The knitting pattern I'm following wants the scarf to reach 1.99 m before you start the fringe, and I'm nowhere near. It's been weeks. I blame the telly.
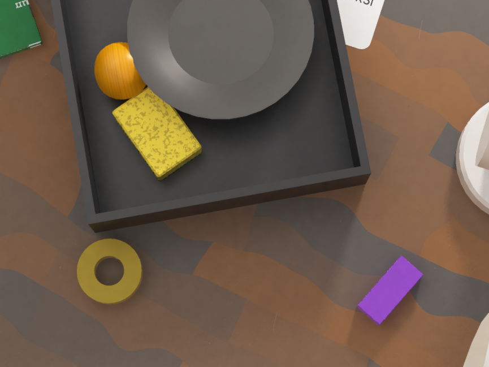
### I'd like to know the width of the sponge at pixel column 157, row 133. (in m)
0.06

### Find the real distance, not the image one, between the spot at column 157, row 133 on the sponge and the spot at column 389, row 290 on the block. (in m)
0.3

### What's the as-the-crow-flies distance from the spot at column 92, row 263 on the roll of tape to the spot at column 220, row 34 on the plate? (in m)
0.28

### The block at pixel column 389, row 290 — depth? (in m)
1.58

